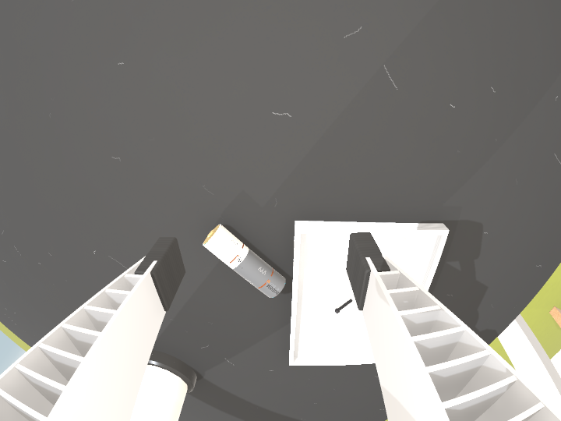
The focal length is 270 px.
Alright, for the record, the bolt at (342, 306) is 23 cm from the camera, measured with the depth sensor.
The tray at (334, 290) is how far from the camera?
22.6 cm.

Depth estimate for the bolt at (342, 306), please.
23 cm.

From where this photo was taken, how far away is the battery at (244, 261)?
The camera is 19.7 cm from the battery at (244, 261).

